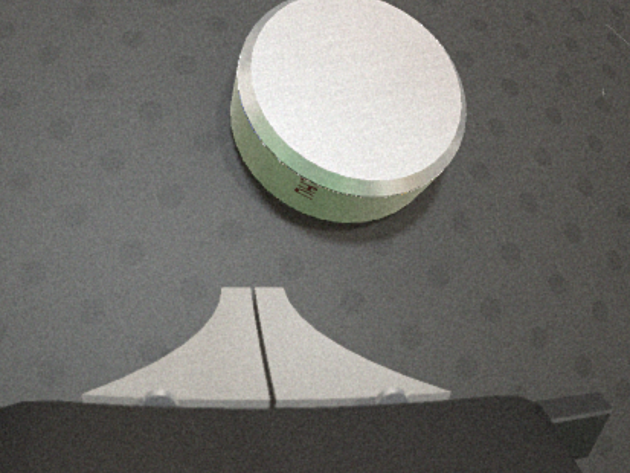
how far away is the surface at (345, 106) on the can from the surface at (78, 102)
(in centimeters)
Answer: approximately 10.2cm
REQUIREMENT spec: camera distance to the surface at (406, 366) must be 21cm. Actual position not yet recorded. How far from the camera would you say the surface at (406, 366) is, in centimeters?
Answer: approximately 21.1cm
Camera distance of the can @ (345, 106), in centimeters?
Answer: approximately 19.6cm
